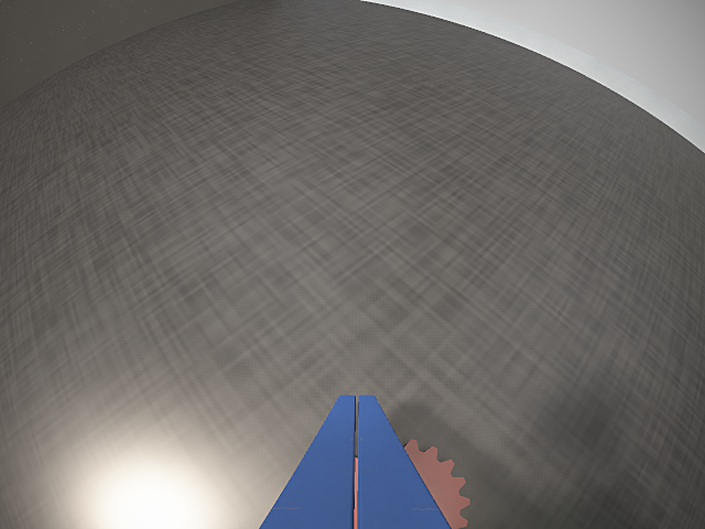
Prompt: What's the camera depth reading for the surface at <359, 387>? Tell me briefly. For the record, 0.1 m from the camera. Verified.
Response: Depth: 0.1 m.

